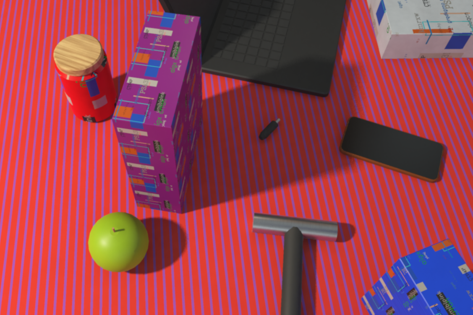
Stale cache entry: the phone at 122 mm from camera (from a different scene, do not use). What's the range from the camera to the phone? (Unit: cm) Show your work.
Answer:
Physical size ≈ 14.3 cm
Edges: (343, 133), (440, 164)
Size in pixels = √((440 − 343)² + (164 − 133)²) = 102 px
Focal length ≈ 510 px
Distance = focal length × physical size / size in pixels = 510 × 14.3 / 102 = 71.5 cm
